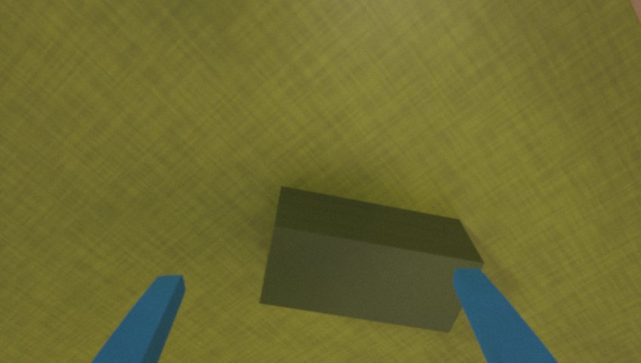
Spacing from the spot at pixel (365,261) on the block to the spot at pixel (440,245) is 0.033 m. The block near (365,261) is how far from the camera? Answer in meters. 0.166 m
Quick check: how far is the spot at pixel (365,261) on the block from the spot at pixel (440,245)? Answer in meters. 0.033 m
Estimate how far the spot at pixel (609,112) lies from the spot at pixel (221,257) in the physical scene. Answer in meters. 0.187 m
